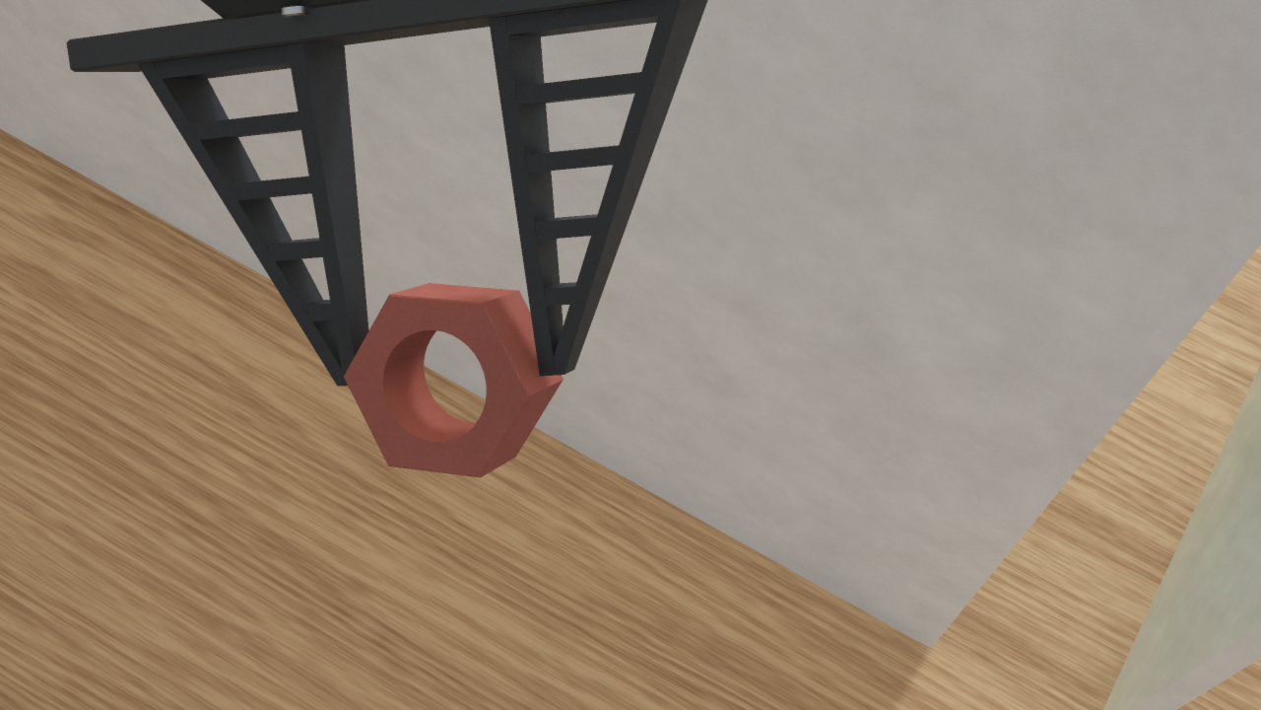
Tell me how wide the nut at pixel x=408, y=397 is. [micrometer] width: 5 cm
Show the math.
True size ≈ 5.0 cm (given)
Answer: 5.0 cm
